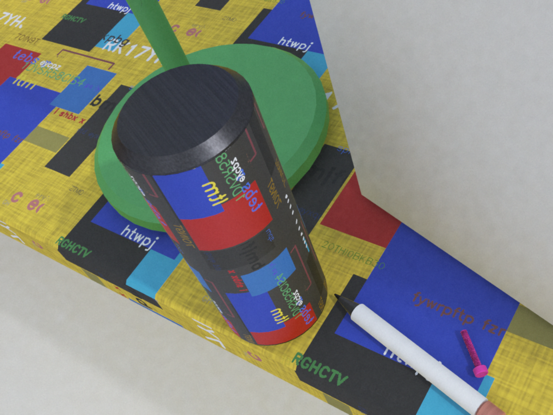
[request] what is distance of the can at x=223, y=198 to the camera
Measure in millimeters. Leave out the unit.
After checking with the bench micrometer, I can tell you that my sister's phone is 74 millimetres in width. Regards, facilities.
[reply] 237
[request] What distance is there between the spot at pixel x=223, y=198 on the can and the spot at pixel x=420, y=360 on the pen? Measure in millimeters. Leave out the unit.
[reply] 117
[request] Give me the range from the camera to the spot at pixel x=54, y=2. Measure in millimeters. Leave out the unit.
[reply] 579
